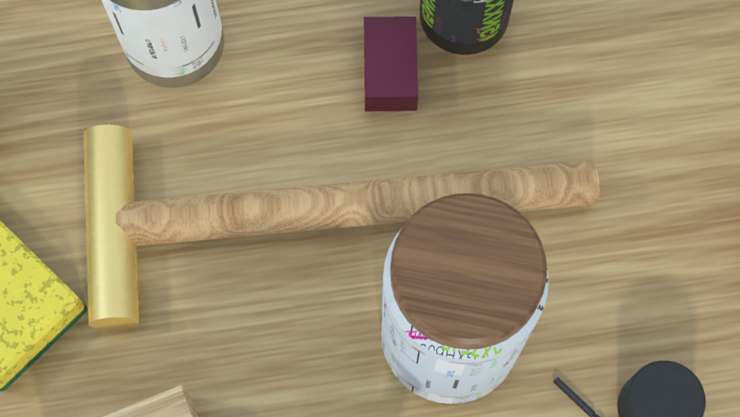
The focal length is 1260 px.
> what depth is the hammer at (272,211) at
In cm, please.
69 cm
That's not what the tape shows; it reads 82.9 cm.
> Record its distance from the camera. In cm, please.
82.9 cm
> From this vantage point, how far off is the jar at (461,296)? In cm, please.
66.4 cm
